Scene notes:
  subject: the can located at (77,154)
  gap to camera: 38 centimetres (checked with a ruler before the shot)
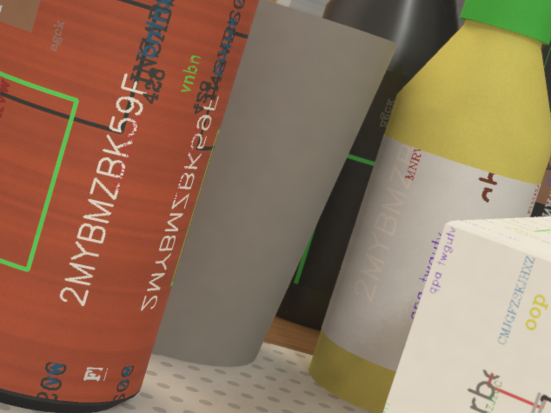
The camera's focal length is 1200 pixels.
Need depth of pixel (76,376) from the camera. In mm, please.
397 mm.
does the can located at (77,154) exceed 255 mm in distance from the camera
Yep.
